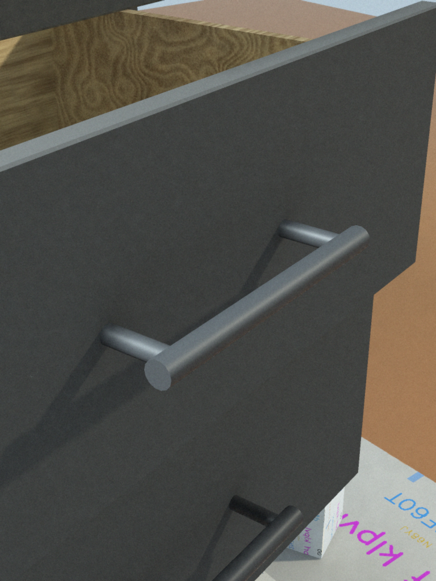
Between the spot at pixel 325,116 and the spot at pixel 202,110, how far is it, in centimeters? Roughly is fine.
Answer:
9 cm.
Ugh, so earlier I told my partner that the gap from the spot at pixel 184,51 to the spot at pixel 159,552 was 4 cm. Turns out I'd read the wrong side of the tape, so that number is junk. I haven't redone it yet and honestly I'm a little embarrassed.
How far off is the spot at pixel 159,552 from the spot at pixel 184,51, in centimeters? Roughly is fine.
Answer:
29 cm.
